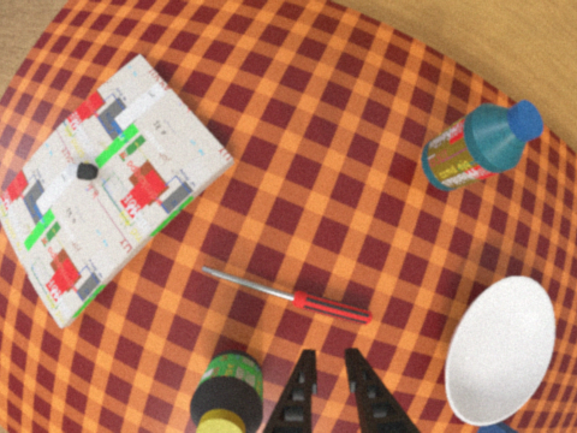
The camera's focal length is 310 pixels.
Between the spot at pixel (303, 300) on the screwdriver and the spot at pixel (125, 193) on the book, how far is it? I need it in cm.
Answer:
The distance is about 18.8 cm.
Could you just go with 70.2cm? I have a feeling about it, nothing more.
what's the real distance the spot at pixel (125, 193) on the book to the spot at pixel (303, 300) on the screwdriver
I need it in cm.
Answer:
It comes to 18.8 cm.
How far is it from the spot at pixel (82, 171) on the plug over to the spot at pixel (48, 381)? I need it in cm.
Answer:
It comes to 23.9 cm.
